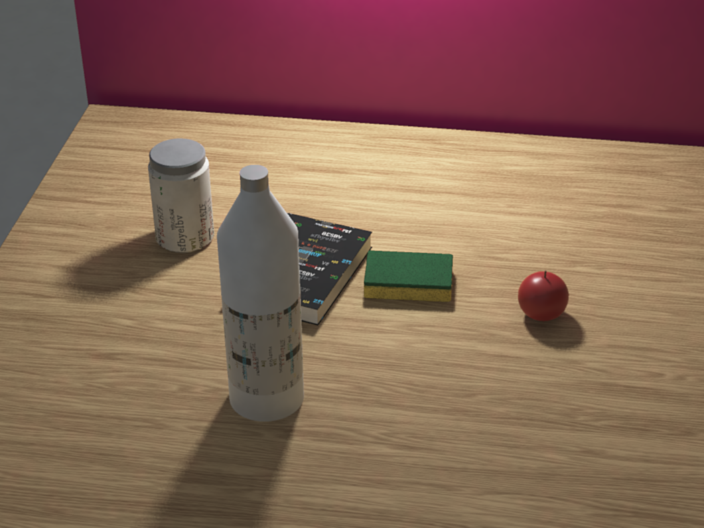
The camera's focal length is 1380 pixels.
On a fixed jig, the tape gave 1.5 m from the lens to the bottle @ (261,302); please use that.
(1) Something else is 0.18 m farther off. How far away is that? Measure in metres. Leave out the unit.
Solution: 1.68
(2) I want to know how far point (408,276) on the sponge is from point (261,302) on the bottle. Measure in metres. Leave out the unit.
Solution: 0.33
